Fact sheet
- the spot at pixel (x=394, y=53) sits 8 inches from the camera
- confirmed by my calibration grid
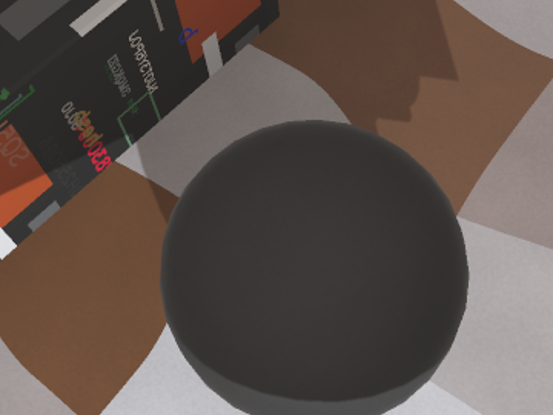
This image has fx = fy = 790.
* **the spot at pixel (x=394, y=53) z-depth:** 8 inches.
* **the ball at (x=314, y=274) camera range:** 5 inches.
